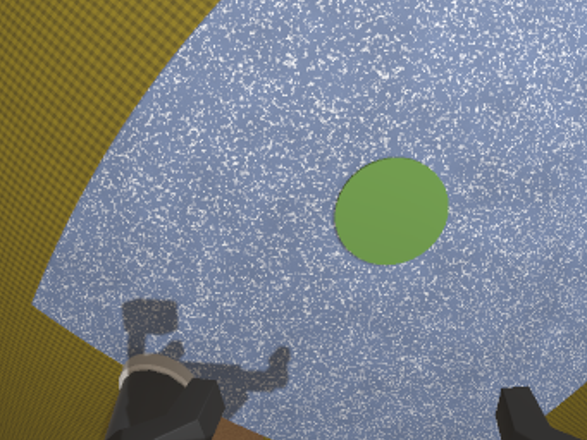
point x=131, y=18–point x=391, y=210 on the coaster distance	112 cm
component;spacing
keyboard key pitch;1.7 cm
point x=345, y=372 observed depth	42.8 cm
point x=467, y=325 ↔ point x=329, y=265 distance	17.4 cm
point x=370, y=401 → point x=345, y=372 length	6.4 cm
